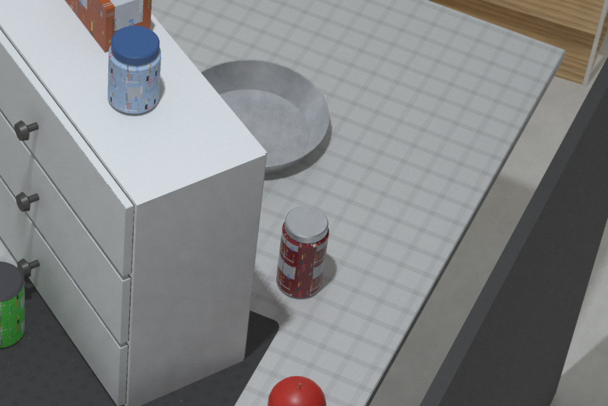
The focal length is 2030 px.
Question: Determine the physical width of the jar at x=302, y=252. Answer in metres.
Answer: 0.07

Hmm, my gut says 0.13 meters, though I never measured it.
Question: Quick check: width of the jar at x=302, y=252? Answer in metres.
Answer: 0.07

